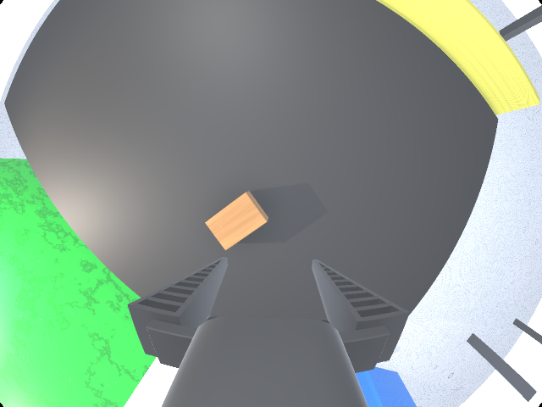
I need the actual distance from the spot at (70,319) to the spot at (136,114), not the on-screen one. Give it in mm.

553 mm

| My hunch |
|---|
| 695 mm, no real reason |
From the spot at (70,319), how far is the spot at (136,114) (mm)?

553 mm

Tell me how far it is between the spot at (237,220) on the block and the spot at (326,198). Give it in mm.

119 mm

